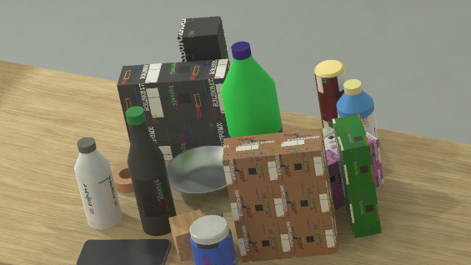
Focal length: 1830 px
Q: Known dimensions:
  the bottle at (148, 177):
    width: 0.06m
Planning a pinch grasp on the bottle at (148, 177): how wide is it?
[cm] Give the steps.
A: True size = 6.0 cm (as stated)
No estimate is needed, so the answer is 6.0 cm.
